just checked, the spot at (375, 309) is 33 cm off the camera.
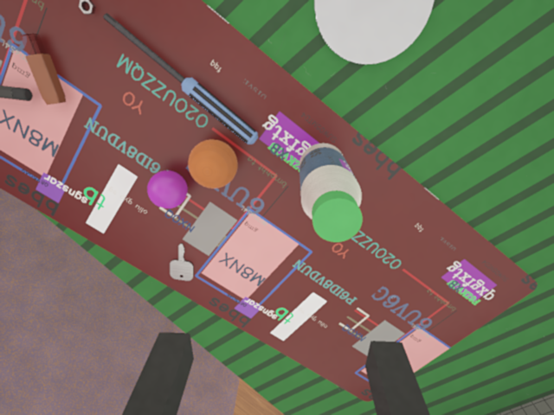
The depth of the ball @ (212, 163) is 23 cm.
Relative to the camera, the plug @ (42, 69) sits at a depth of 24 cm.
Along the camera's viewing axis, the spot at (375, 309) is 33 cm out.
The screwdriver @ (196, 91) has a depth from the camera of 23 cm.
